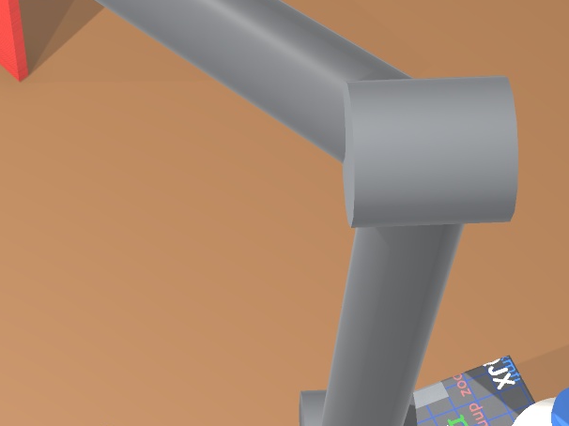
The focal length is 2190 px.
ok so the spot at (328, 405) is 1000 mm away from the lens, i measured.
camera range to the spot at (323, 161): 2060 mm
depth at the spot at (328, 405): 1000 mm
